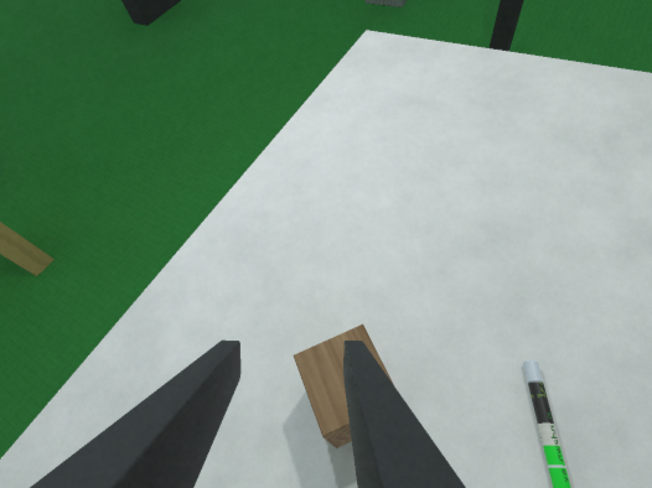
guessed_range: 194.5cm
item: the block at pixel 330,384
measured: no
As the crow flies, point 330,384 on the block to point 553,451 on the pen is 14.5cm.
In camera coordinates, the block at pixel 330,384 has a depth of 21cm.
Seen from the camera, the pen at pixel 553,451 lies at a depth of 23.2cm.
